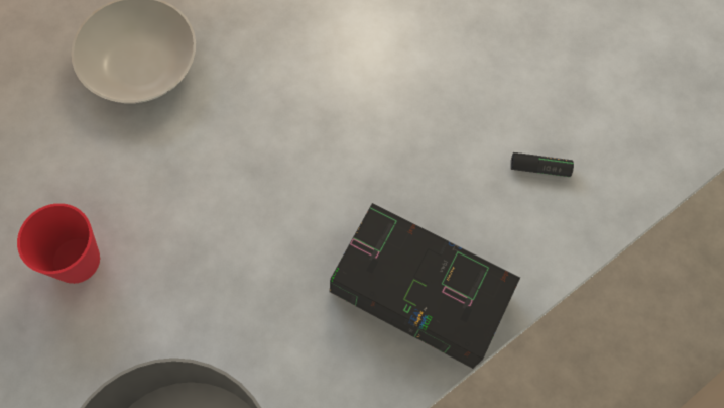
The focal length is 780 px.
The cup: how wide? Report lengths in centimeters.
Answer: Approximately 8.6 centimetres
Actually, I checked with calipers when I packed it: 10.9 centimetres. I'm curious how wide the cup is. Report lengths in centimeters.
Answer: 10.9 centimetres
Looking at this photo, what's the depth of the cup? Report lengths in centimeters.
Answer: Approximately 113.1 centimetres
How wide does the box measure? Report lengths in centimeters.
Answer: Approximately 13.7 centimetres
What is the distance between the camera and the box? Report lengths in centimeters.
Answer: Approximately 104.6 centimetres
